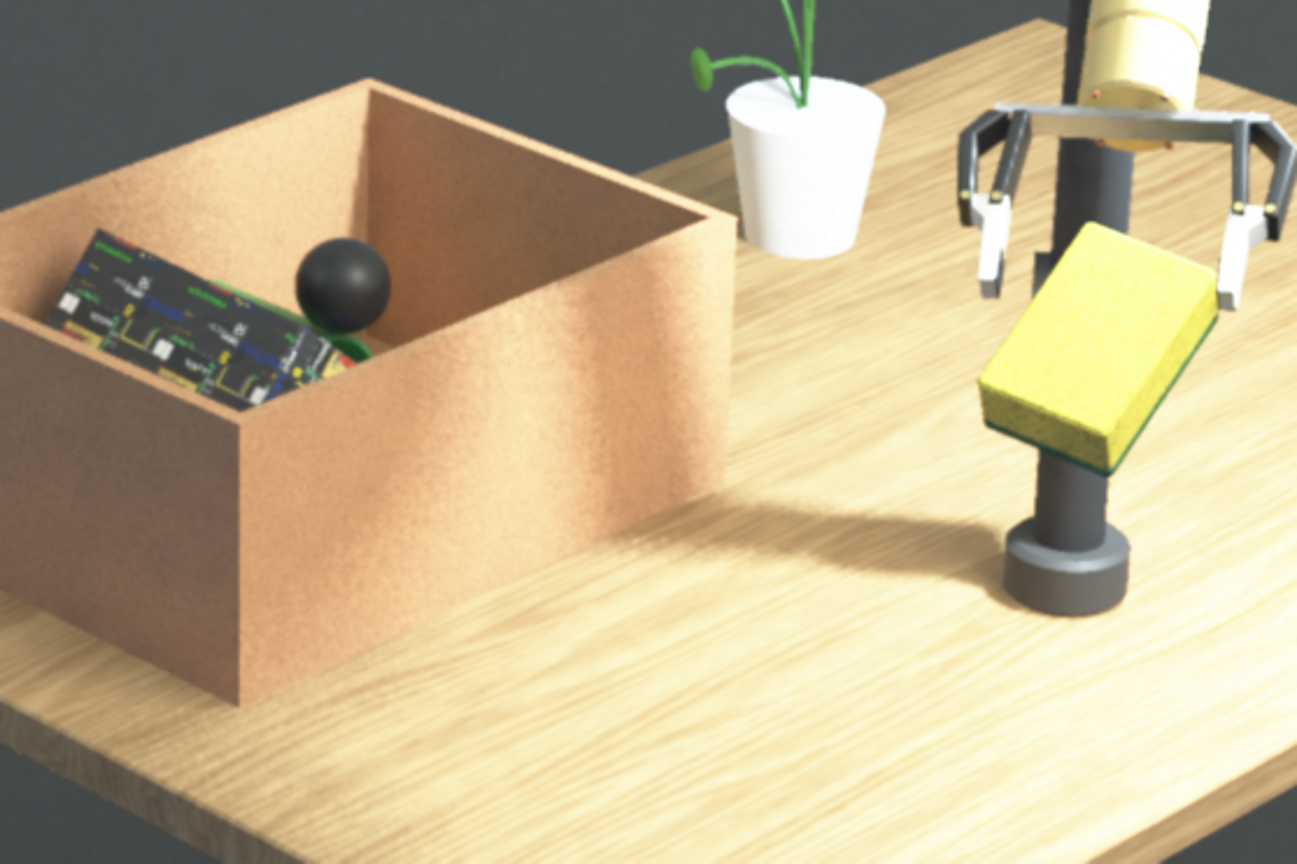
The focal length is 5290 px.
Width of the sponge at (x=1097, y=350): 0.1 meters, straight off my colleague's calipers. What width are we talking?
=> 0.1 meters
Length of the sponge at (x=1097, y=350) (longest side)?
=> Around 0.15 meters
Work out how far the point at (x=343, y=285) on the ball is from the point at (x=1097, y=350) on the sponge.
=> Around 0.87 meters
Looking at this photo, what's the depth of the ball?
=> Around 3.96 meters
